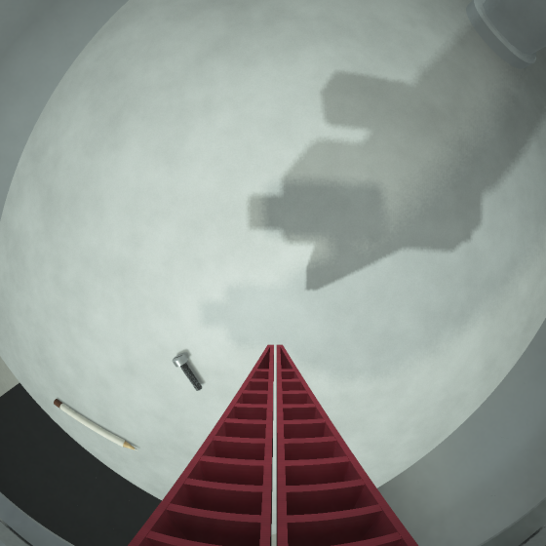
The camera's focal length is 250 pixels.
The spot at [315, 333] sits 168 mm from the camera.
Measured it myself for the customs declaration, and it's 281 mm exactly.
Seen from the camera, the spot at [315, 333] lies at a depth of 281 mm.
